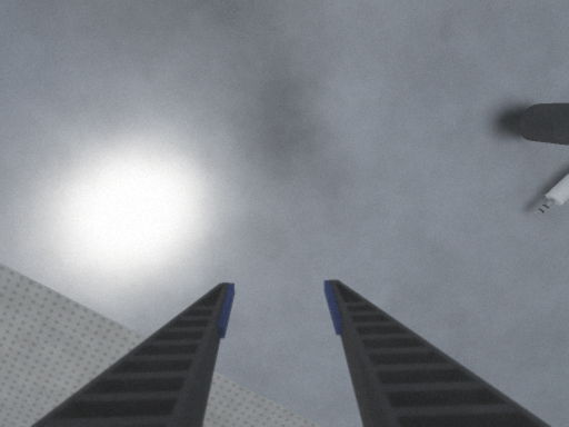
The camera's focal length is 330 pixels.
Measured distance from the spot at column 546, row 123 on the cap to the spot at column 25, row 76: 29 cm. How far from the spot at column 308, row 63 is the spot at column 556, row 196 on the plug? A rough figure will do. 17 cm
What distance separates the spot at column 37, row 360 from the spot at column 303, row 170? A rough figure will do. 129 cm
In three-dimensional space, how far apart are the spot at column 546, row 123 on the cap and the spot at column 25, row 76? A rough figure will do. 29 cm
